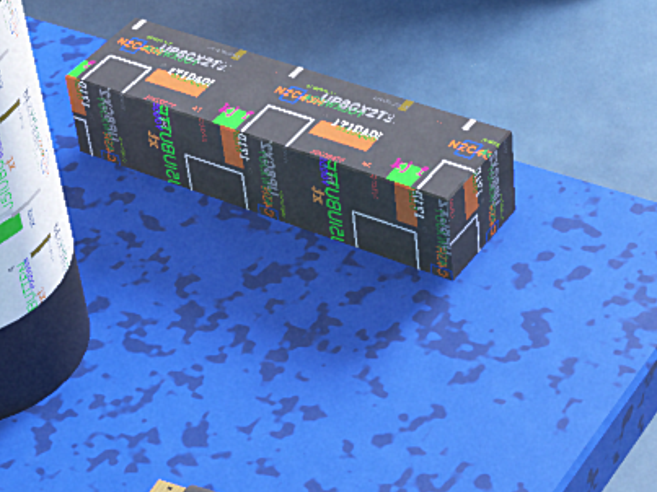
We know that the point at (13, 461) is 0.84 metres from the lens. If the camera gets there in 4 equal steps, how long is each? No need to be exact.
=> 0.21 metres
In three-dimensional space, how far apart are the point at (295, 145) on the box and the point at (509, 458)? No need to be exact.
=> 0.18 metres
